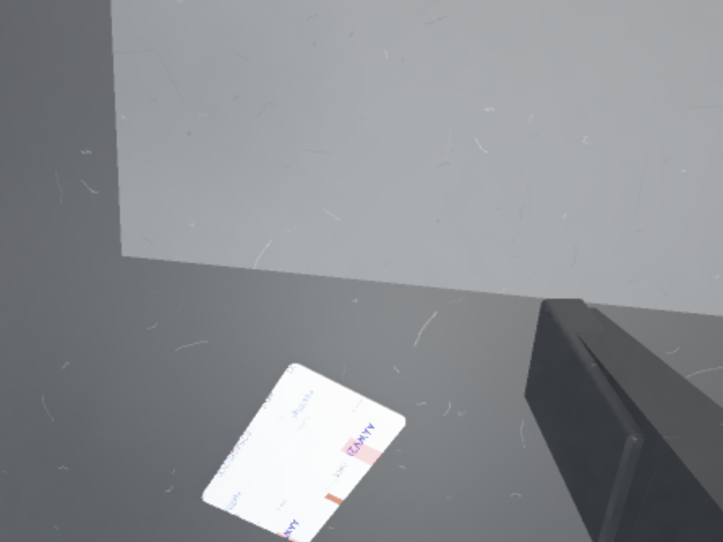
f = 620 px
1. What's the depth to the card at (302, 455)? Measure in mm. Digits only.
267
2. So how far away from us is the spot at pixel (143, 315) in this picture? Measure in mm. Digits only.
235
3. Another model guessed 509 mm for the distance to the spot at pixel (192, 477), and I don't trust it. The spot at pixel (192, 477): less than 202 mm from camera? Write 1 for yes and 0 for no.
0
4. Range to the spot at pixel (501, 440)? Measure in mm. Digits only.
266
